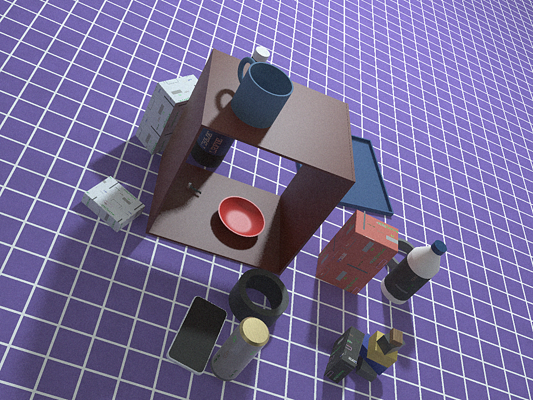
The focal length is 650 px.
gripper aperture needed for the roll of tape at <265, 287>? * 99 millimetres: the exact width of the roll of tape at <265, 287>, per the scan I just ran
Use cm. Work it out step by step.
Actual size = 9.9 cm, as given
There's nothing to calculate: the width is 9.9 cm.
